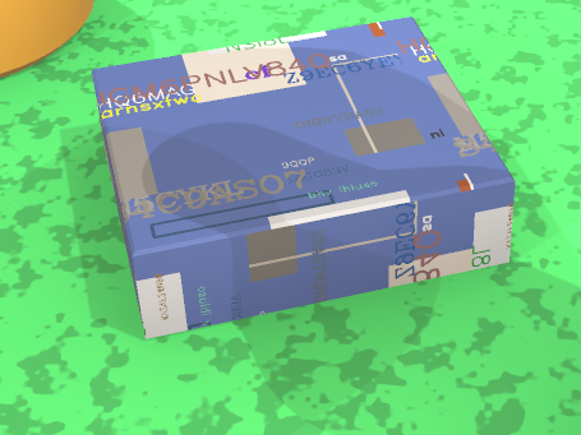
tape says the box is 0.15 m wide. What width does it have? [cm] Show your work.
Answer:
Physical size ≈ 15.0 cm (as stated)
There's nothing to calculate: the width is 15.0 cm.
